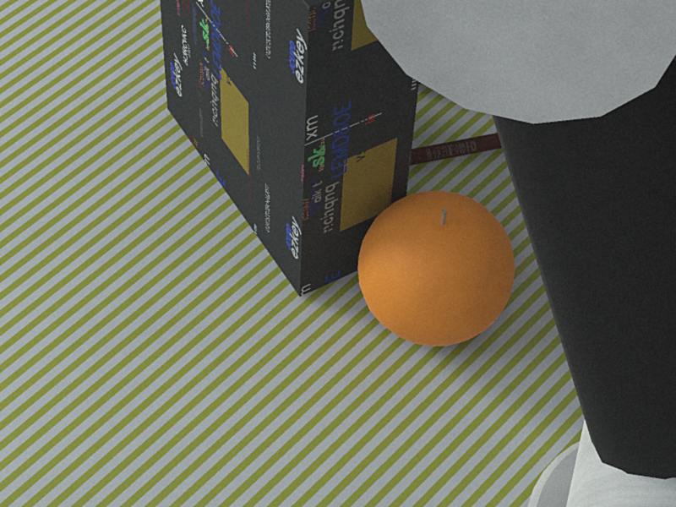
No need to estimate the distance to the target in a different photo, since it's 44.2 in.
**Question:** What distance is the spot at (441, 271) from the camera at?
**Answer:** Approx. 30.8 in

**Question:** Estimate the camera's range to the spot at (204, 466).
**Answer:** Approx. 31 in

